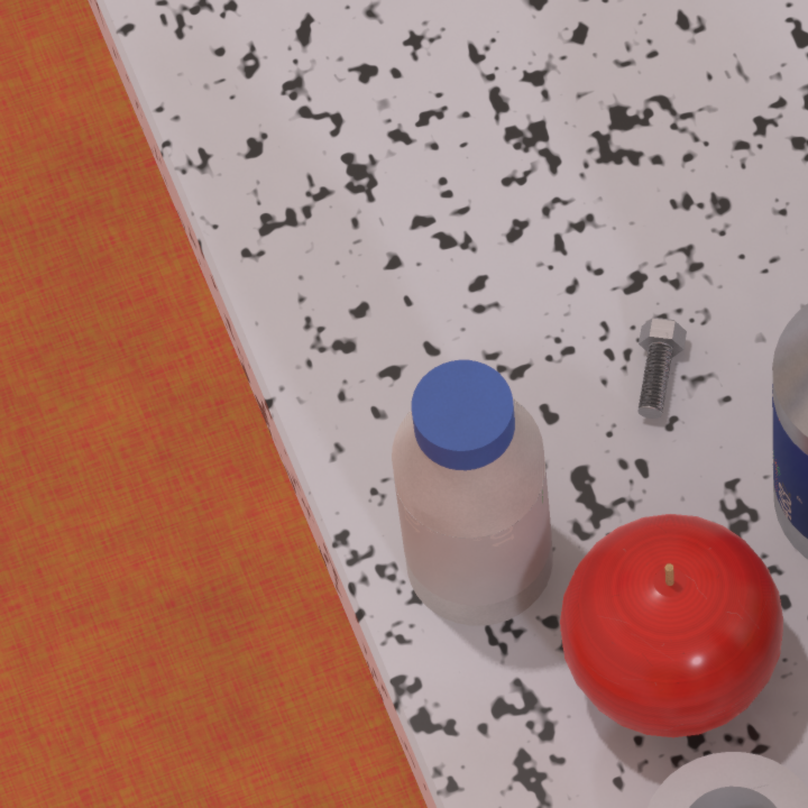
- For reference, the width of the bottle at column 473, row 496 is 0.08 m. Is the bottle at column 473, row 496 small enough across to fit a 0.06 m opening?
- No
